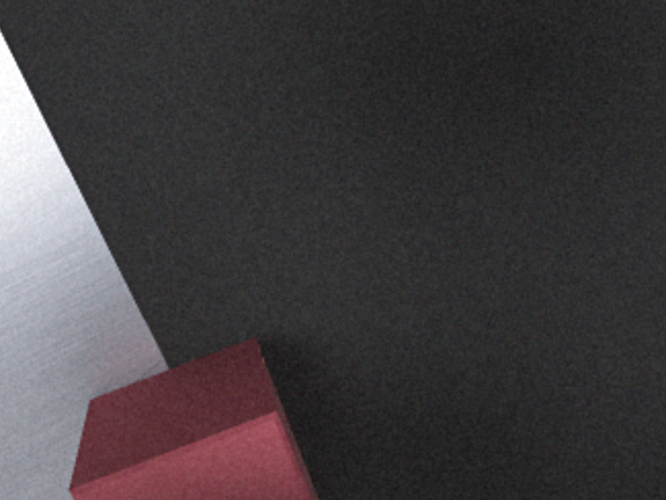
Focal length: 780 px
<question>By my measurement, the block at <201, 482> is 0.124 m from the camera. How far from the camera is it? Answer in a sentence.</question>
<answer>In camera coordinates, the block at <201, 482> has a depth of 0.124 m.</answer>
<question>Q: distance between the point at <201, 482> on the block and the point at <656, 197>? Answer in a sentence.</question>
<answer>The 3D distance between the point at <201, 482> on the block and the point at <656, 197> comes to 0.11 m.</answer>
